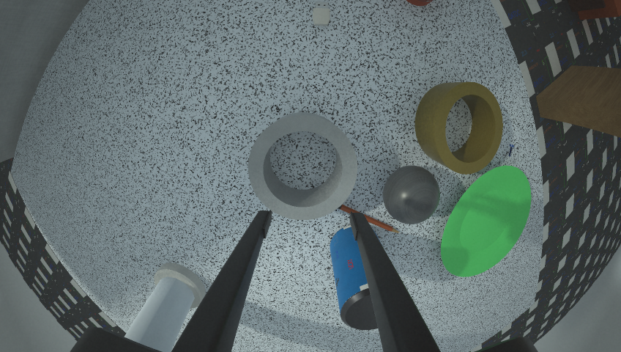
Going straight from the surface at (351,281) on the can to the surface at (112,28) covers 17.2 in.
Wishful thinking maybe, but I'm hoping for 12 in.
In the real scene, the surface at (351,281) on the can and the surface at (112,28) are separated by 17.2 in, point to point.
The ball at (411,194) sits 8.8 in from the camera.
